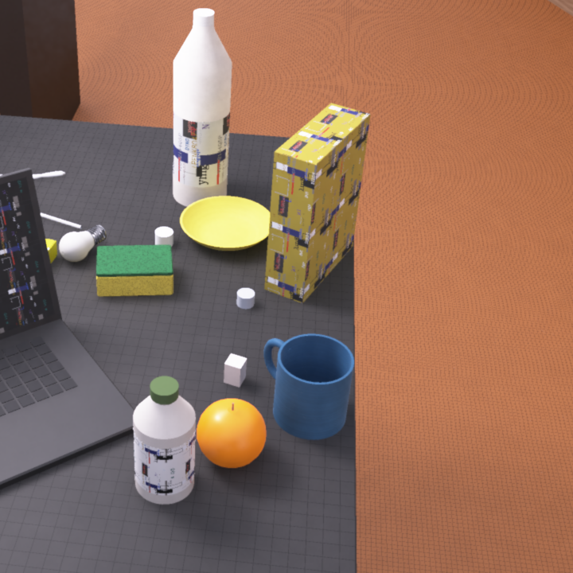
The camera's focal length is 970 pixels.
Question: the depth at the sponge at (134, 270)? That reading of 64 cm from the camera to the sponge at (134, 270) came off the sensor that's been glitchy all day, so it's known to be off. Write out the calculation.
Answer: Real size: about 10.5 cm
Edges: (96, 271), (172, 269)
Apparent size = sqrt((172 - 96)^2 + (271 - 269)^2) = 76 px
Distance = focal length * real size / apparent size = 970 * 10.5 / 76 = 134.0 cm
